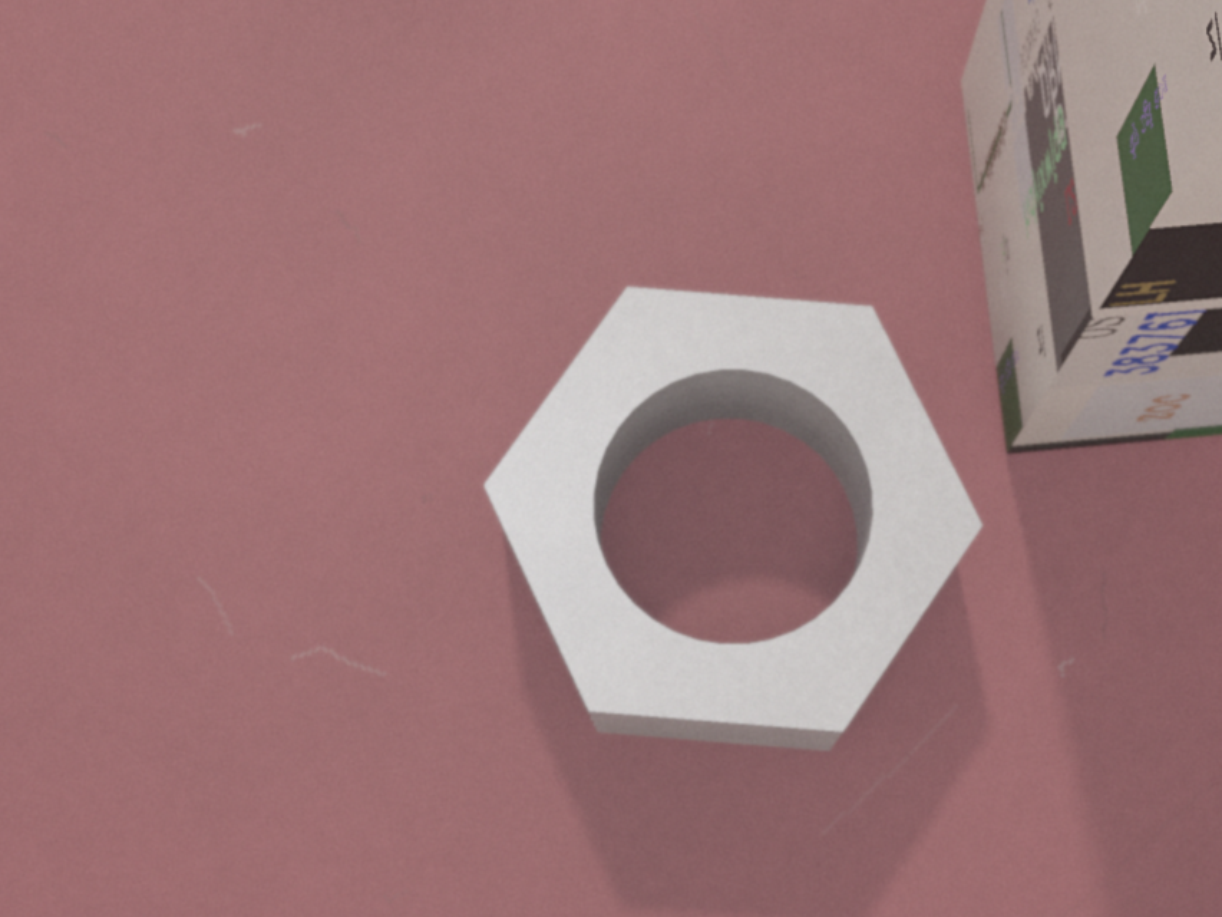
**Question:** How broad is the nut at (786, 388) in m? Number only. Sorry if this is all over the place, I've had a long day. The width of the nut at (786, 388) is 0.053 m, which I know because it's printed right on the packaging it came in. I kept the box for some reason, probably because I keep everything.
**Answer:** 0.053

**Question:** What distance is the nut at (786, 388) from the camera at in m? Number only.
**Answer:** 0.305

